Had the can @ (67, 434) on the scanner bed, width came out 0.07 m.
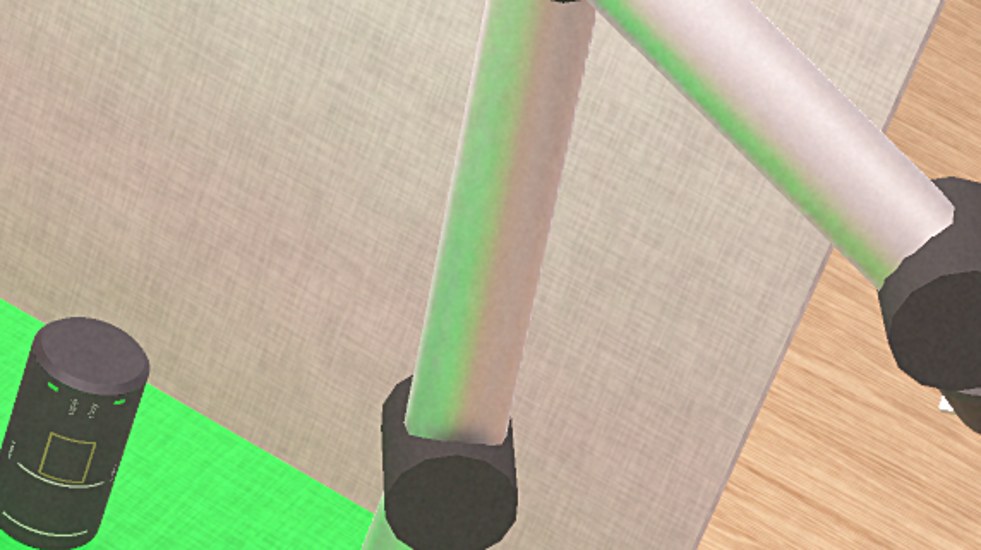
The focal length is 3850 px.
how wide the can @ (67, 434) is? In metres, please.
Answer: 0.07
